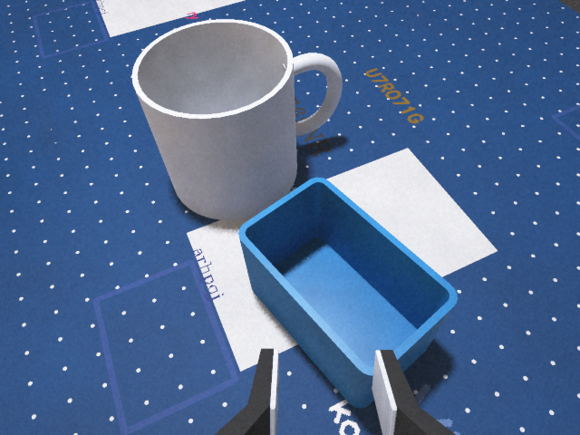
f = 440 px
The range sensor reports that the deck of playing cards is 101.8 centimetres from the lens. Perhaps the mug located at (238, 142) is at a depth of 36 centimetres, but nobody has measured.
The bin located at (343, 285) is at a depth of 26 centimetres.
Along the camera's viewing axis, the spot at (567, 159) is 31.5 centimetres out.
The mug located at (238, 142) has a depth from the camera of 24 centimetres.
